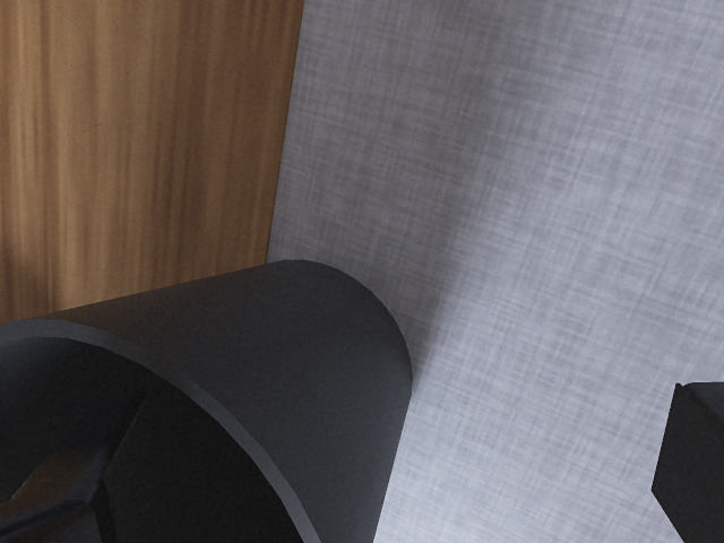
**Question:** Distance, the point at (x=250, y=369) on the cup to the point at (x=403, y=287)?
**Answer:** That's roughly 6.7 centimetres.

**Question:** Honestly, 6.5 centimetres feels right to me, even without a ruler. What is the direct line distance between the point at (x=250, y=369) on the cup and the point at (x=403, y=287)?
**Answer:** Close to 6.7 centimetres.

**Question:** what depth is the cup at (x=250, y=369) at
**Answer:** Its depth is about 9.6 centimetres.

